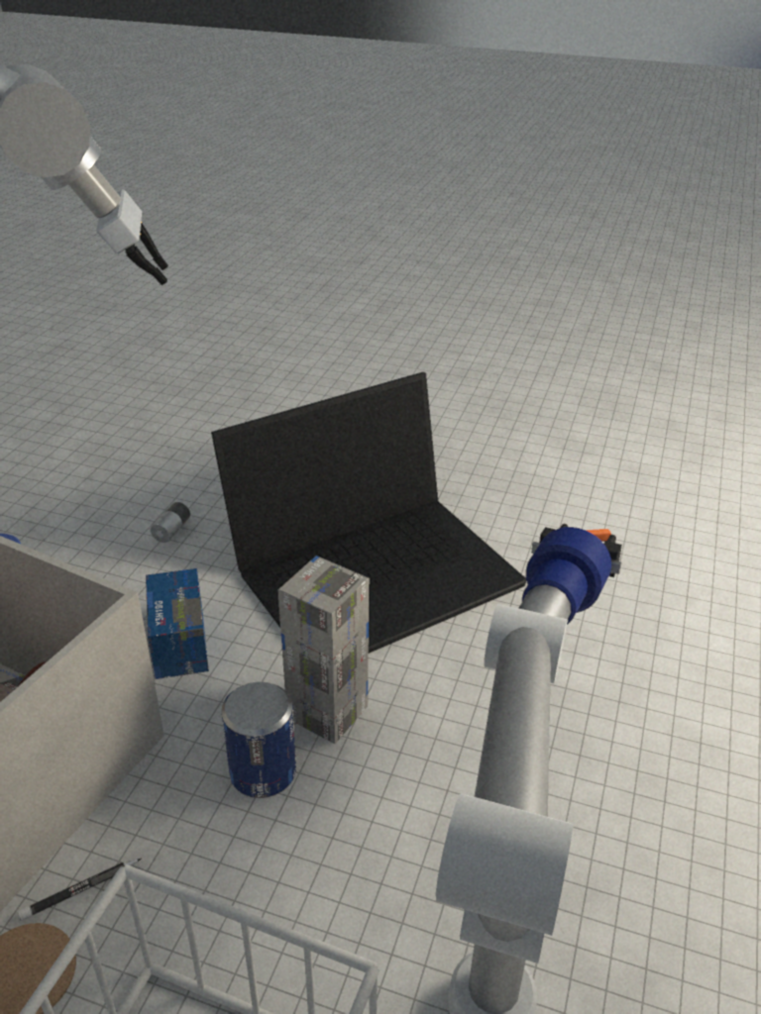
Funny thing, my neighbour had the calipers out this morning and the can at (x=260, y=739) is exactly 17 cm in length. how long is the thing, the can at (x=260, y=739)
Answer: Along its longest axis, the can at (x=260, y=739) measures 17 cm.
